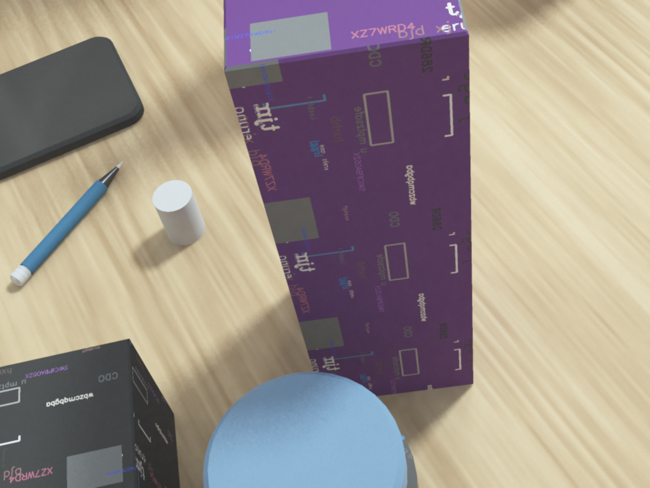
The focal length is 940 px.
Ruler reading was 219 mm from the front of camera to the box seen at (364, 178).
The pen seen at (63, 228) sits 361 mm from the camera.
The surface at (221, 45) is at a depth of 419 mm.
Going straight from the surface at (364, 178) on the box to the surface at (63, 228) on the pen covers 180 mm.
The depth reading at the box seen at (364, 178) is 219 mm.
